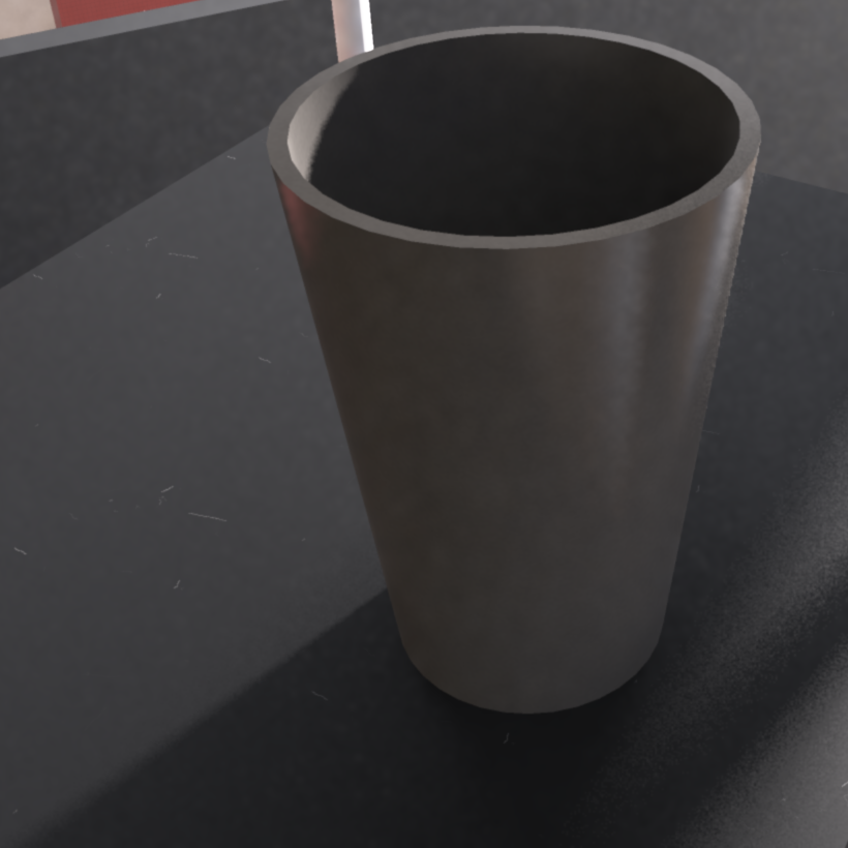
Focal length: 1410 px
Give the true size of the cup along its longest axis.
11.3 centimetres

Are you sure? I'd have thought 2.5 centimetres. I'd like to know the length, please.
11.3 centimetres

